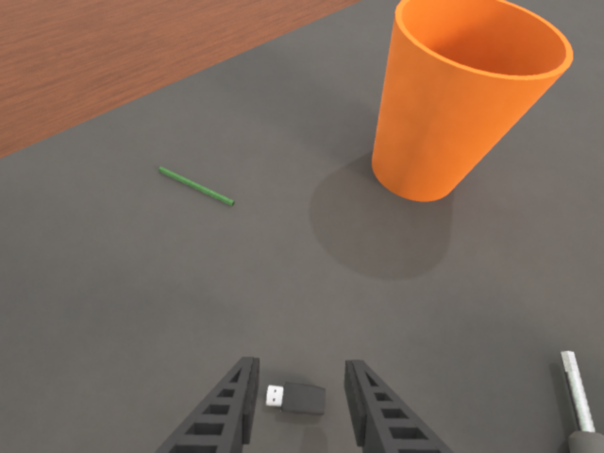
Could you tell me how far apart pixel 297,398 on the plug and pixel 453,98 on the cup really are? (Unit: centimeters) about 15.3 cm
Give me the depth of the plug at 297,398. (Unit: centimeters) about 15.3 cm
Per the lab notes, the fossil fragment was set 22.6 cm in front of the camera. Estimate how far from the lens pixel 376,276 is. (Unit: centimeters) about 20 cm
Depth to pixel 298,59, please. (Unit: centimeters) about 32.3 cm
